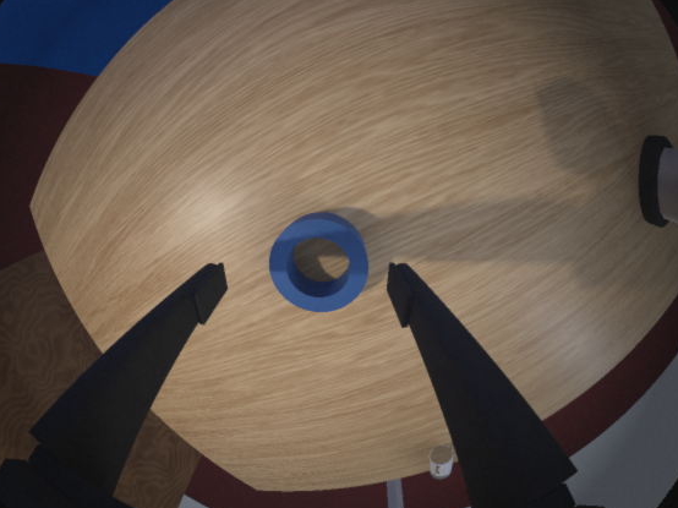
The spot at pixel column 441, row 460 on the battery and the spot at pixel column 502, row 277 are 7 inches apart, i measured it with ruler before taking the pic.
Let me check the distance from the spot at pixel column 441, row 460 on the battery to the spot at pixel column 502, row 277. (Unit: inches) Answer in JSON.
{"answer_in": 7}
